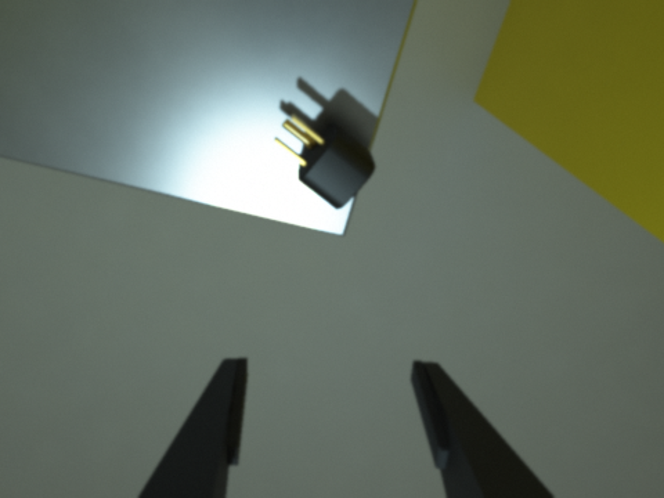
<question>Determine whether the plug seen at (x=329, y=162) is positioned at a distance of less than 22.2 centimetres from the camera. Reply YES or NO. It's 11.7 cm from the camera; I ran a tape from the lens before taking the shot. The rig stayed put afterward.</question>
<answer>YES</answer>
